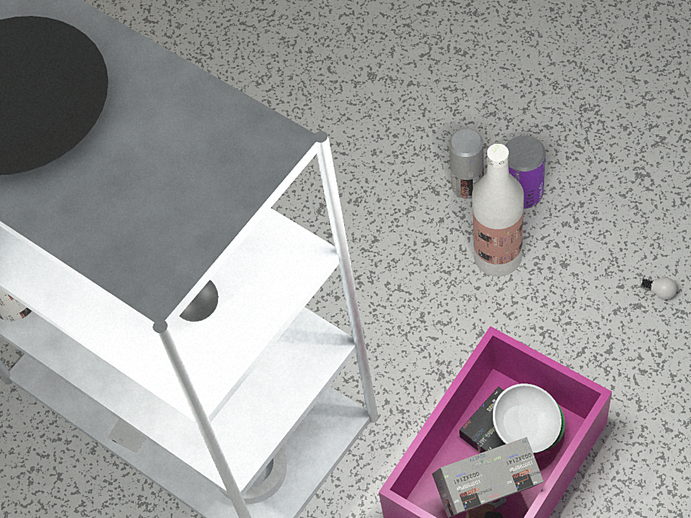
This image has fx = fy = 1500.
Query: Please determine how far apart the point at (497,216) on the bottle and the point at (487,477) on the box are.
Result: Estimated: 0.4 metres.
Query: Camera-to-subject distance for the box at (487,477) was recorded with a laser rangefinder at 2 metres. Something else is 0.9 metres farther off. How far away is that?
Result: It works out to 2.9 metres.
